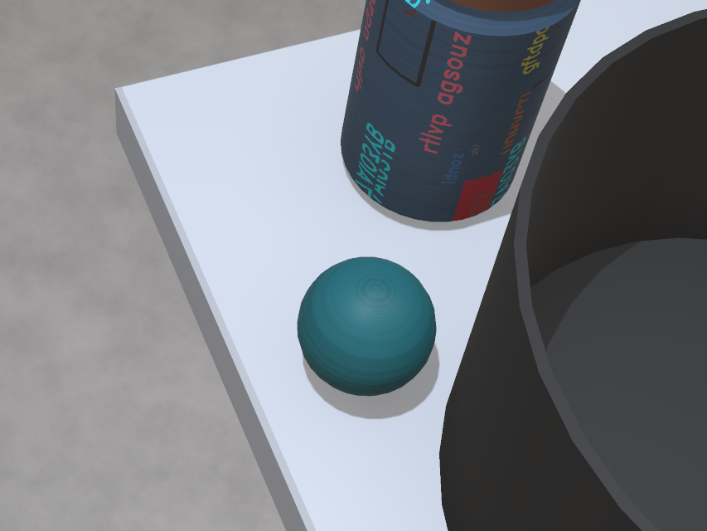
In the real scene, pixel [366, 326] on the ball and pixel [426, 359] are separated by 0.026m, point to point.
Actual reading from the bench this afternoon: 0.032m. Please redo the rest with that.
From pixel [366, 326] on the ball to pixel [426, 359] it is 0.032m.
